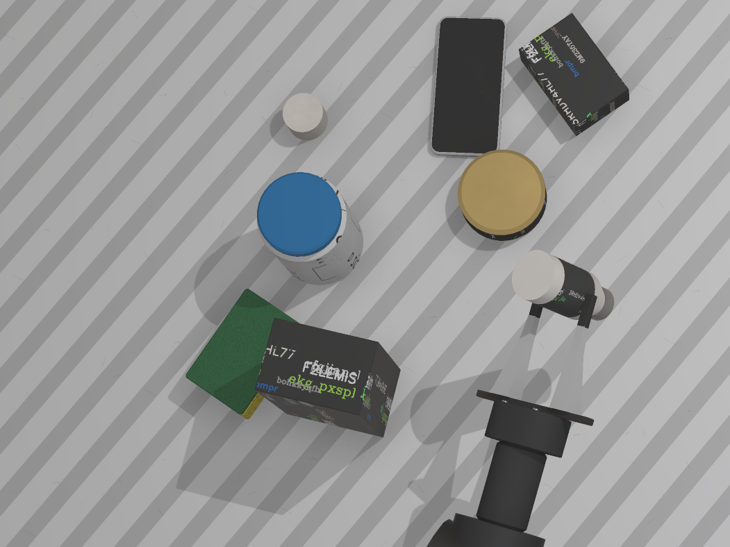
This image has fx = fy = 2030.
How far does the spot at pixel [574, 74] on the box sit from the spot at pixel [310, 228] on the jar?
0.31 m
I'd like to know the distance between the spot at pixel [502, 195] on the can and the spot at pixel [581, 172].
0.09 m
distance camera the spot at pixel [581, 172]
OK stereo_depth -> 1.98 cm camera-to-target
1.98 cm can't be right. It looks like about 1.98 m.
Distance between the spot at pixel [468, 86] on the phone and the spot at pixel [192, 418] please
0.43 m
